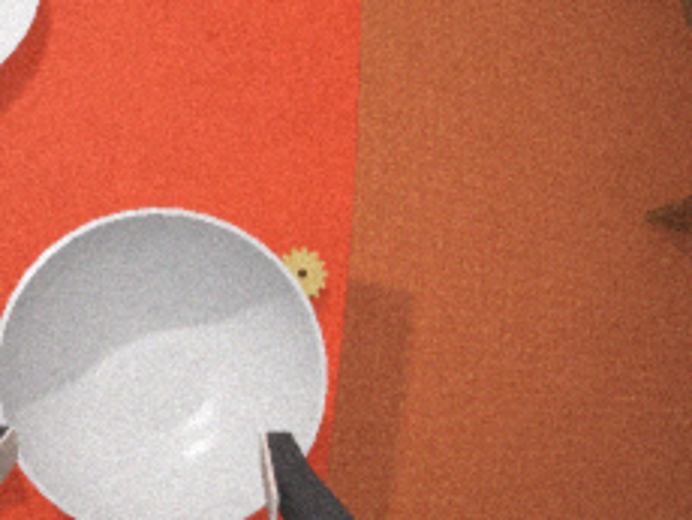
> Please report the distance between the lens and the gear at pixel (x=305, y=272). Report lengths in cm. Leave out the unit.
36.2
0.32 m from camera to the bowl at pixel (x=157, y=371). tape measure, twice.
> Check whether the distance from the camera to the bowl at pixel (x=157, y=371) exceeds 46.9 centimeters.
no
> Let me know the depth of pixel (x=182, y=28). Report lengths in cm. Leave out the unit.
36.9
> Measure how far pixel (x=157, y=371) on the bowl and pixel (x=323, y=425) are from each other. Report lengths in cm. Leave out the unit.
11
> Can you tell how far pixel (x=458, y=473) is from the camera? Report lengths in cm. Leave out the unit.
141.9
